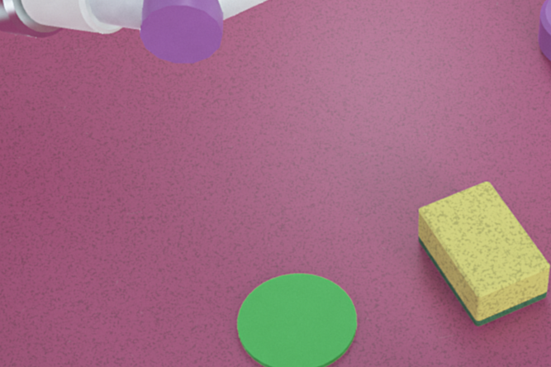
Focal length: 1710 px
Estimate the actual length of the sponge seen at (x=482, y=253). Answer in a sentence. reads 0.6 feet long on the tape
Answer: The true length of the sponge seen at (x=482, y=253), not its pixel size, is 0.6 feet.
